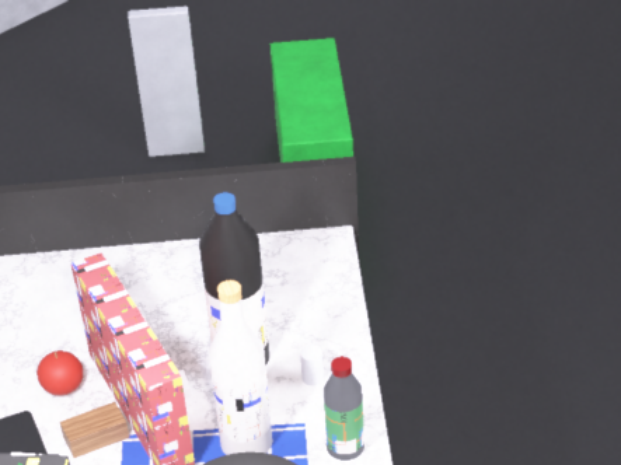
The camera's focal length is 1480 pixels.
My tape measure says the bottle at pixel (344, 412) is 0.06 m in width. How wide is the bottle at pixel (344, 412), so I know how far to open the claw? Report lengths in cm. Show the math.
Real size = 6.0 cm (your figure)
Answer: 6.0 cm
